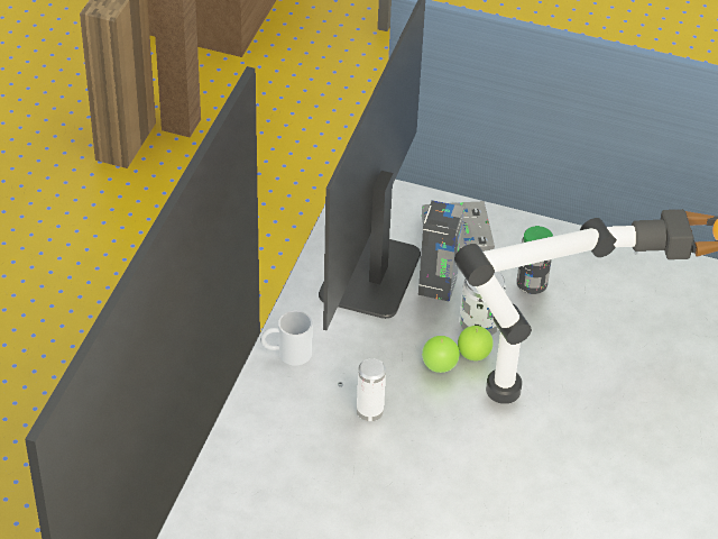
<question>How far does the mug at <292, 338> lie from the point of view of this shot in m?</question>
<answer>Approximately 3.54 metres.</answer>
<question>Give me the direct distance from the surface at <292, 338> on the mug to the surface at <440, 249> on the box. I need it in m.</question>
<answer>Approximately 0.36 metres.</answer>
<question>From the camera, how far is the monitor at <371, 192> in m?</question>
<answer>Approximately 3.57 metres.</answer>
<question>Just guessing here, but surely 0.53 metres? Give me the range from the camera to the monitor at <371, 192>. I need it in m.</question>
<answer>Approximately 3.57 metres.</answer>
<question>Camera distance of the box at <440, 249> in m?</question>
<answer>Approximately 3.63 metres.</answer>
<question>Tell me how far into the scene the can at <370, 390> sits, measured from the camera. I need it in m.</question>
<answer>Approximately 3.43 metres.</answer>
